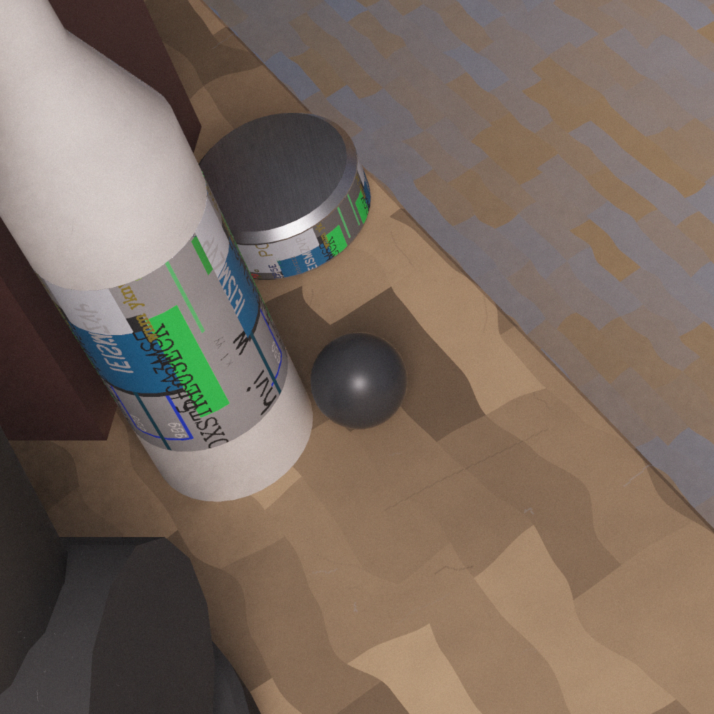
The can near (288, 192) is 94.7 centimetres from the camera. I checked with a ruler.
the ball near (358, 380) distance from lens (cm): 85.2
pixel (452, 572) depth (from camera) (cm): 82.4
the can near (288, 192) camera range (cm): 94.7
